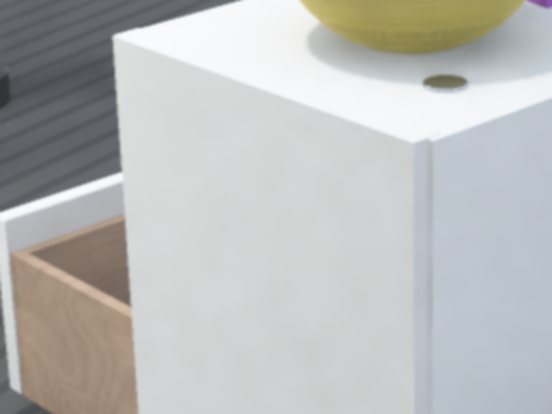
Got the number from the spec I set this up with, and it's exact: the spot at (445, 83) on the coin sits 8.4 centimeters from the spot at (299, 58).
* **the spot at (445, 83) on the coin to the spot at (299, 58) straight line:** 8.4 centimeters
